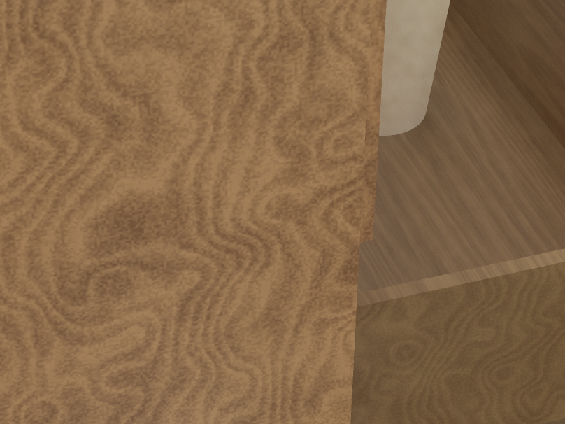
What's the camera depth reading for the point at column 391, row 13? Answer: Roughly 33.7 inches.
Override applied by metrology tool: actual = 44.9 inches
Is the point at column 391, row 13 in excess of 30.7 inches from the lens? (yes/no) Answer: Yes.
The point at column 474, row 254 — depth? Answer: Roughly 43.9 inches.
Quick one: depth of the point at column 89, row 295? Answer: Roughly 30.7 inches.
